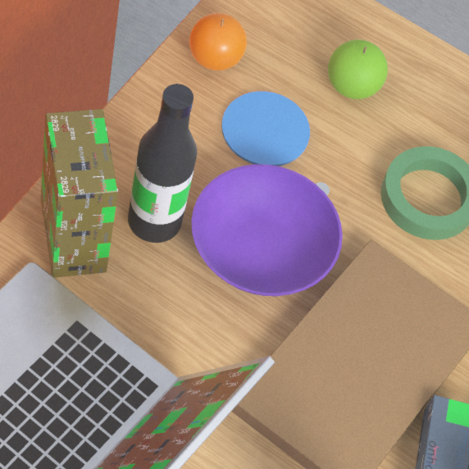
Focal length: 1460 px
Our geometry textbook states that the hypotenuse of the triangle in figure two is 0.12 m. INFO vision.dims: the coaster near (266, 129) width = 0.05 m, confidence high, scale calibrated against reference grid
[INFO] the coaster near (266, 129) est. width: 0.05 m
